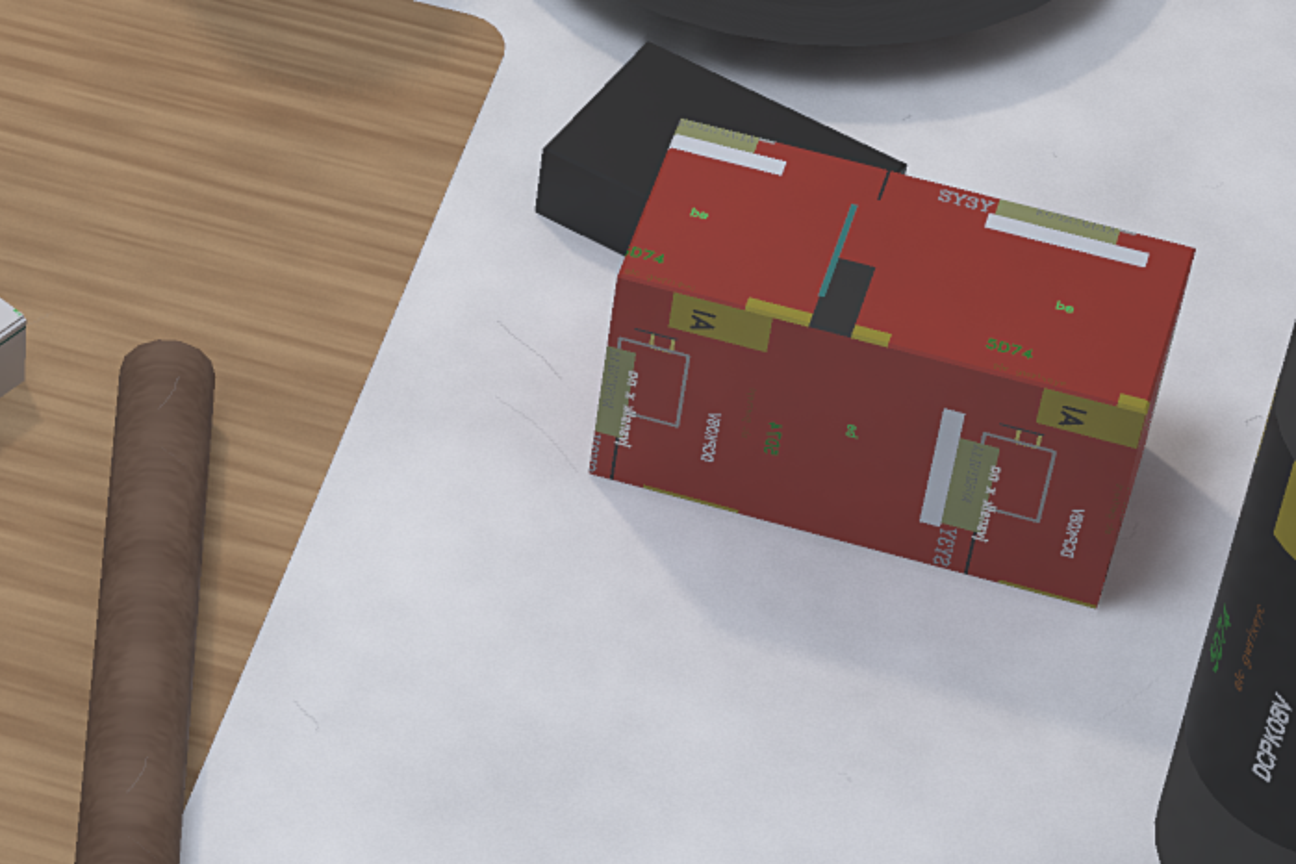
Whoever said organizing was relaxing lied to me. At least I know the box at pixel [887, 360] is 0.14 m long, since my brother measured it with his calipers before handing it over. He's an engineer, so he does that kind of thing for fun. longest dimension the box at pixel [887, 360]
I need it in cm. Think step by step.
Physical span ≈ 14.0 cm, as given
So the length is 14.0 cm.
